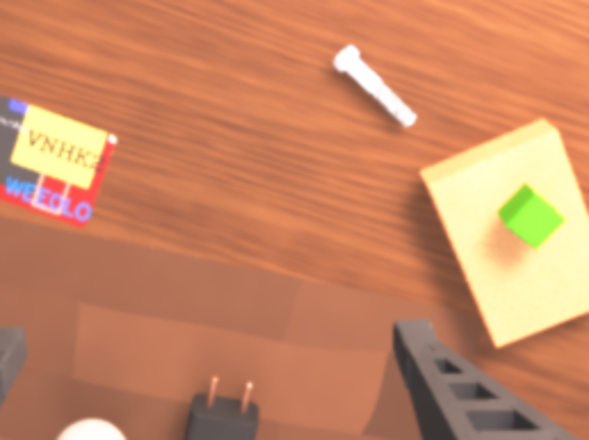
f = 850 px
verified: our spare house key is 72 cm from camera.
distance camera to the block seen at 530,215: 40.4 cm
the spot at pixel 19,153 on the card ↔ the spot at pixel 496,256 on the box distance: 24.8 cm
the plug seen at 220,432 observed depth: 46.8 cm
